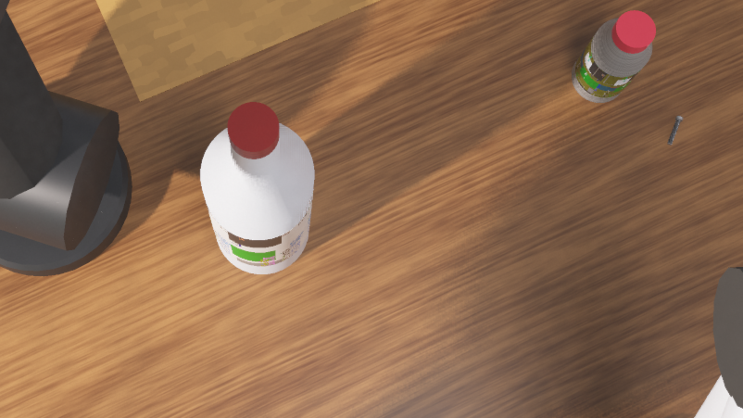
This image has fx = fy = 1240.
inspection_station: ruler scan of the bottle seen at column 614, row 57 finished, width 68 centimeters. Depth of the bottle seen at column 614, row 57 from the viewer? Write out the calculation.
68 centimeters can't be right, so I'll go by the picture.
Actual size: about 4.3 cm
Edges: (592, 38), (637, 73)
Apparent size = sqrt((637 - 592)^2 + (73 - 38)^2) = 57 px
Depth = focal length * actual size / apparent size = 1240 * 4.3 / 57 = 93.5 cm
